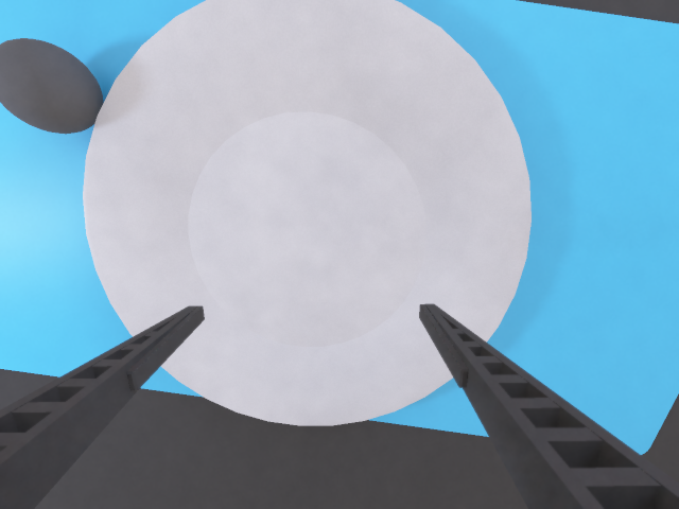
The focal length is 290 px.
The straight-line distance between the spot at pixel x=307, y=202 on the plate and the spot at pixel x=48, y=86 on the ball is 133 mm.
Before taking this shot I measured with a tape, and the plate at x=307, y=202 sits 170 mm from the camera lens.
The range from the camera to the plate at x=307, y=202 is 170 mm.
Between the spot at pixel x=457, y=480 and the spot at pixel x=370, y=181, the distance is 238 mm.
